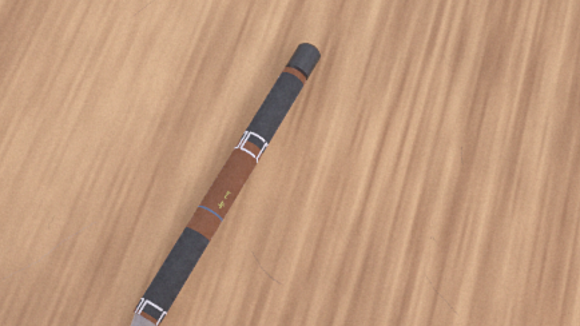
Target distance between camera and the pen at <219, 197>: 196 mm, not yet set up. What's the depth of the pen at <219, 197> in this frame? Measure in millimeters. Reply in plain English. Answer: It's roughly 174 mm from the lens.
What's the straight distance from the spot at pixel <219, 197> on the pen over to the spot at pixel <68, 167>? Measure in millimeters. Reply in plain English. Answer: ~42 mm
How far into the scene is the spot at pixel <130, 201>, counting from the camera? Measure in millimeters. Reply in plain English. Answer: I'd estimate 176 mm.
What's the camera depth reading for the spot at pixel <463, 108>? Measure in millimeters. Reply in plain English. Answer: It's 206 mm away.
